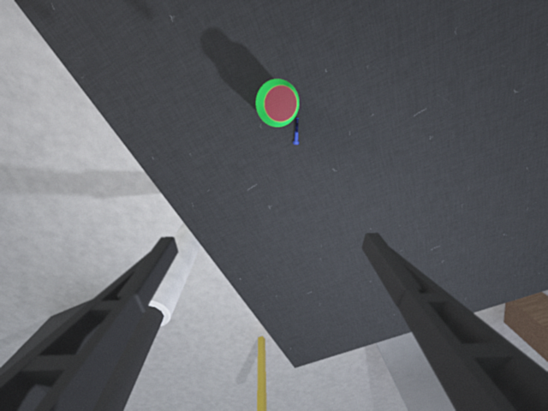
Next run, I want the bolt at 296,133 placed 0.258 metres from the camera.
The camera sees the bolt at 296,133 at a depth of 0.322 metres.
